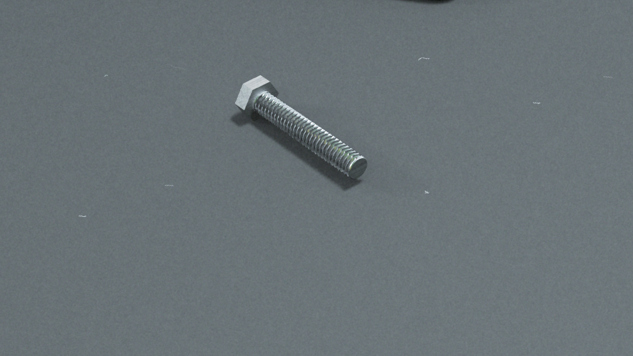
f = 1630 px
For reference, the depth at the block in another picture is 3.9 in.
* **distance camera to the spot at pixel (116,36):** 22.4 in
